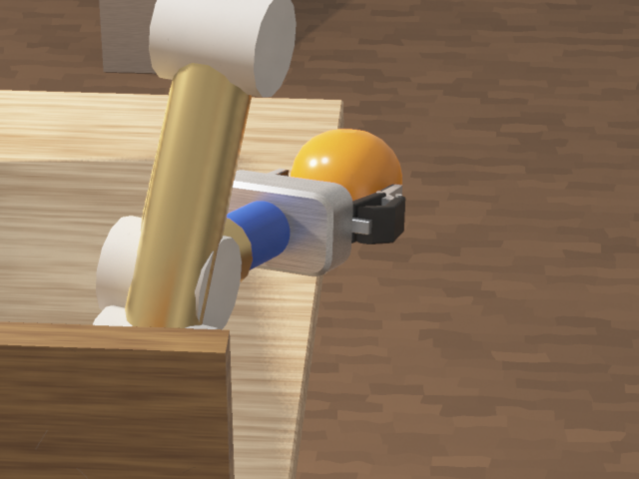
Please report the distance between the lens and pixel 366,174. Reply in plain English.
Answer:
Roughly 1.75m from the viewpoint.
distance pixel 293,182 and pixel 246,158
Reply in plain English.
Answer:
The distance is about 0.46m.
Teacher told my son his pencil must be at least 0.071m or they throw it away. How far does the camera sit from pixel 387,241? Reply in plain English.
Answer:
The camera is 1.69m from pixel 387,241.
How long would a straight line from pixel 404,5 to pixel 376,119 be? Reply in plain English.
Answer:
About 0.44m.
